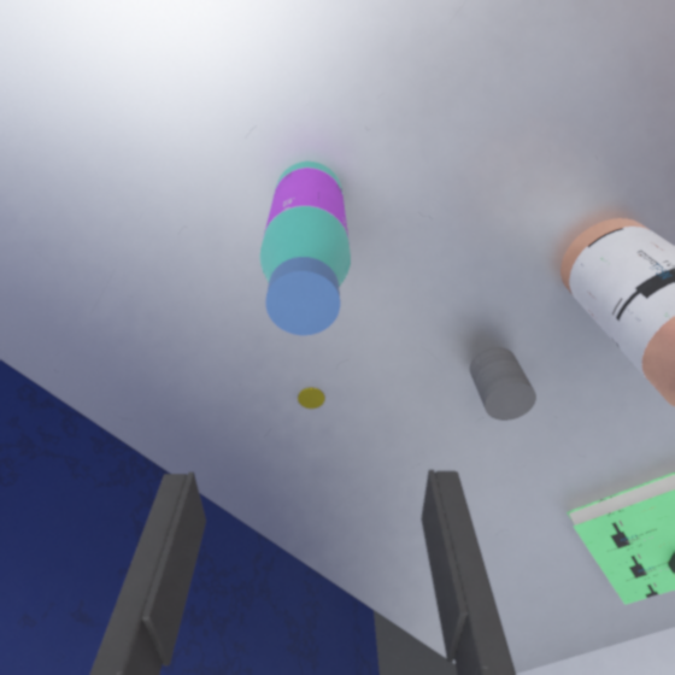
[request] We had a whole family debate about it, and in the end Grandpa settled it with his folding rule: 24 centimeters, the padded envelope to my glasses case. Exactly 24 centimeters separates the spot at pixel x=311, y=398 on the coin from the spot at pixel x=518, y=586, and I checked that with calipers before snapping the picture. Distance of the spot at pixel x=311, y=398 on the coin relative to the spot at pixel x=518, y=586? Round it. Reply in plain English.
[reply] The distance from the spot at pixel x=311, y=398 on the coin to the spot at pixel x=518, y=586 is 24 centimeters.
